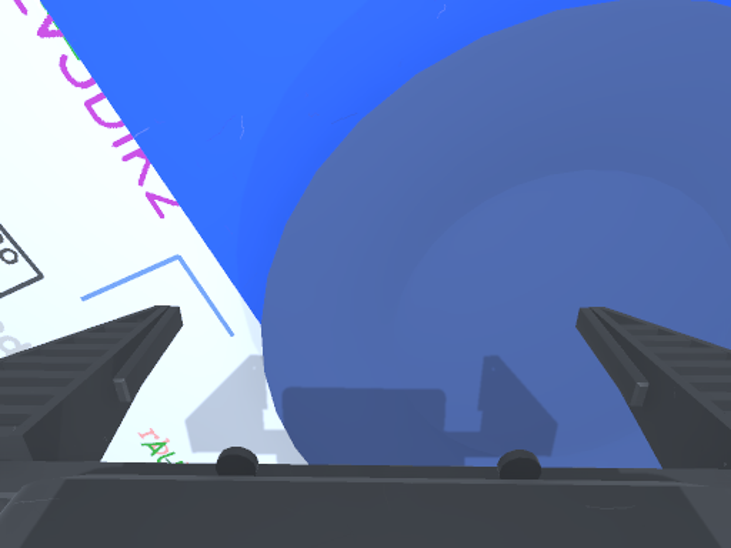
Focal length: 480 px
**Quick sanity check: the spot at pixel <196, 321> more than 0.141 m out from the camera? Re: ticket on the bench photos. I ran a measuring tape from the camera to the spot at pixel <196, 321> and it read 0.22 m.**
Yes

